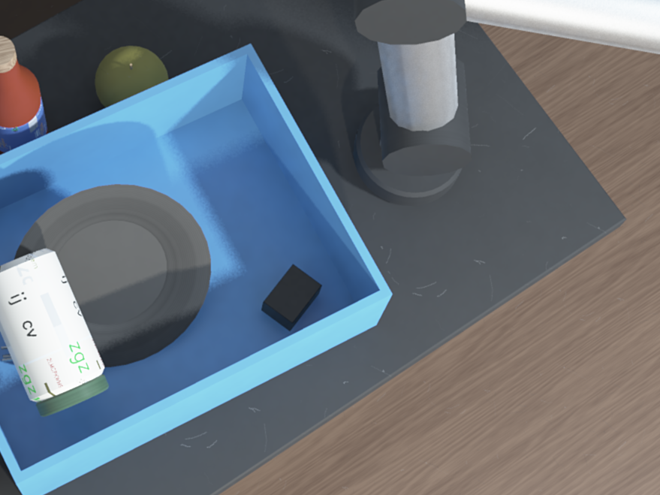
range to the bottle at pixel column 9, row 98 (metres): 1.45
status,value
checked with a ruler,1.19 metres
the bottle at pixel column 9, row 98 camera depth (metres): 1.19
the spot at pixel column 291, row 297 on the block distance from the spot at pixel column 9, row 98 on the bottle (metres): 0.29
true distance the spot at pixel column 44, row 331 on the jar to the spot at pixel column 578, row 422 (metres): 1.08
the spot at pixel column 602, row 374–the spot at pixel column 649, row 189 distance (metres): 0.29
